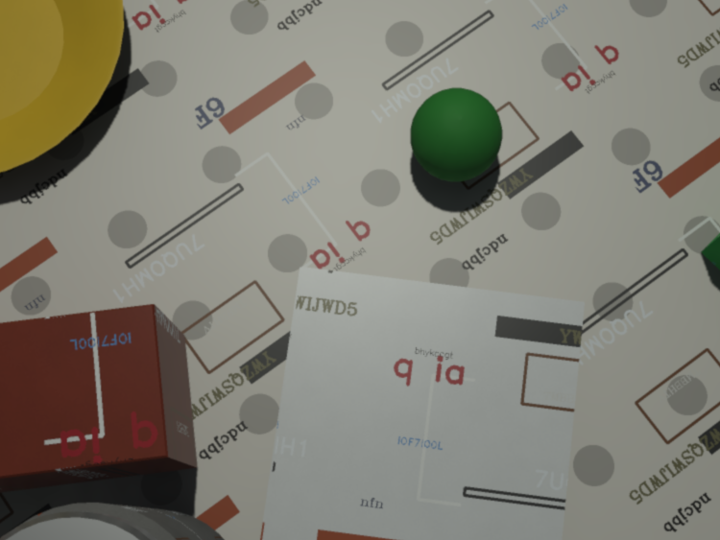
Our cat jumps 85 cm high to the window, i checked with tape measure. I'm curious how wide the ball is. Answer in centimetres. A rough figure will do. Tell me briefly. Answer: Close to 4 cm.
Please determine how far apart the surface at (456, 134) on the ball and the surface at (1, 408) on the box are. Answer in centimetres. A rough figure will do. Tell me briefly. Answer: roughly 23 cm
